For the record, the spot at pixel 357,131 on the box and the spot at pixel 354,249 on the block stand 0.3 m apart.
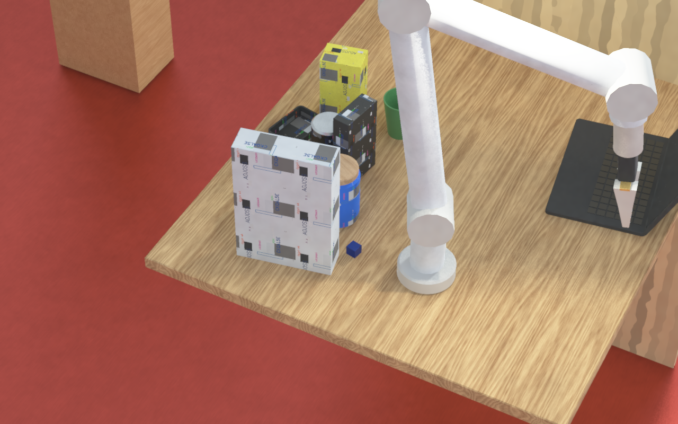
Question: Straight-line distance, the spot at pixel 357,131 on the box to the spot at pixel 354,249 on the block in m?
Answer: 0.3 m

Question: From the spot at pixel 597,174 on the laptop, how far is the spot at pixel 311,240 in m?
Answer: approximately 0.8 m

